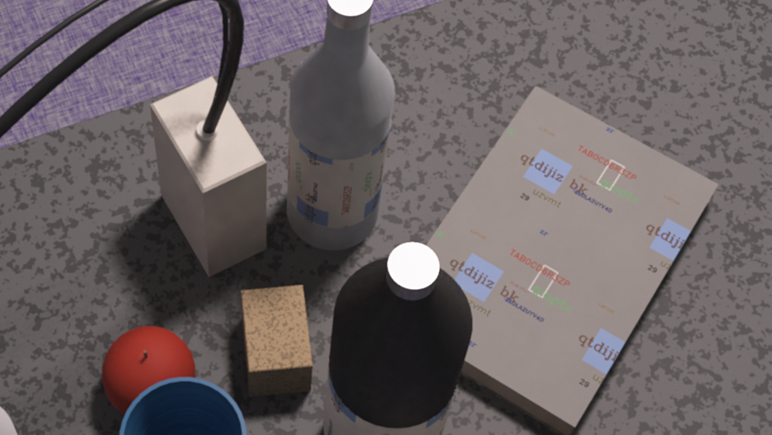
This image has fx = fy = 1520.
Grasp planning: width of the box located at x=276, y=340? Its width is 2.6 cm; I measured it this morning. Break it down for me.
True size = 2.6 cm (your figure)
So the width is 2.6 cm.
